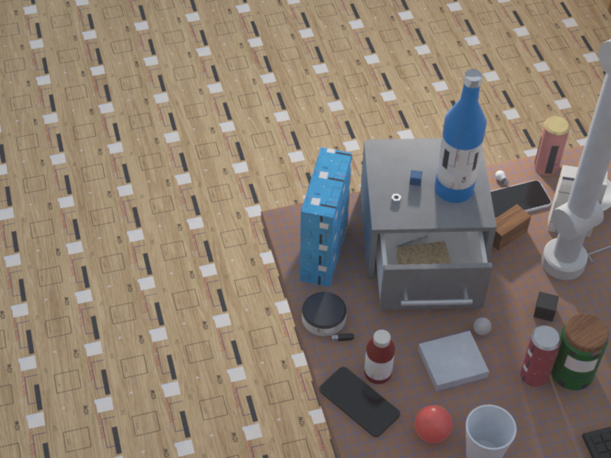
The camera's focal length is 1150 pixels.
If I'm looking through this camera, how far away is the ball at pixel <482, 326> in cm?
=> 217 centimeters
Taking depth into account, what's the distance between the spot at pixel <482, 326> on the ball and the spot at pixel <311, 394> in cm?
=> 77 centimeters
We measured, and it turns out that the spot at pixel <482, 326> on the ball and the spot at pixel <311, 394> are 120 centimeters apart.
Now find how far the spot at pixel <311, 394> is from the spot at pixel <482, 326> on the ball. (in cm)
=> 120 centimeters
